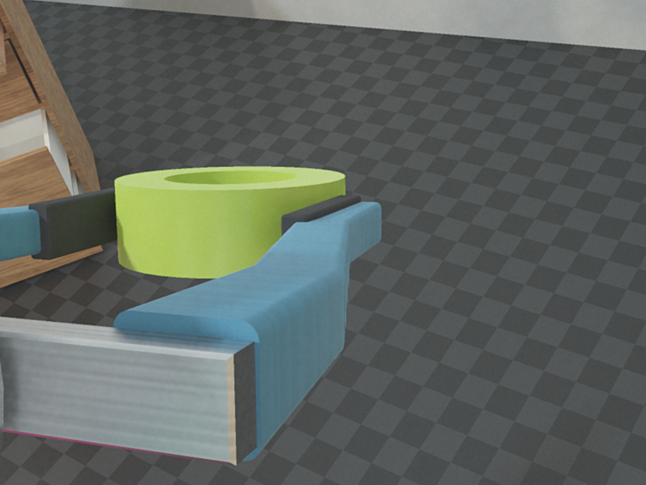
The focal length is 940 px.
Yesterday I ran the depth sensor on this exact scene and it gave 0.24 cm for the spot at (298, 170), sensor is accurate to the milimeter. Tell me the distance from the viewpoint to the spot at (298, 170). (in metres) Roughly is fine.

It looks closer to 0.24 m, so I'd double-check that 0.24 cm.

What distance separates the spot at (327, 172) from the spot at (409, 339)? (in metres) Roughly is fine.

1.31 m.

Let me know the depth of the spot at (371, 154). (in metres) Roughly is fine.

1.91 m.

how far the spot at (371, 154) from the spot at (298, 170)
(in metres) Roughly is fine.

1.68 m.

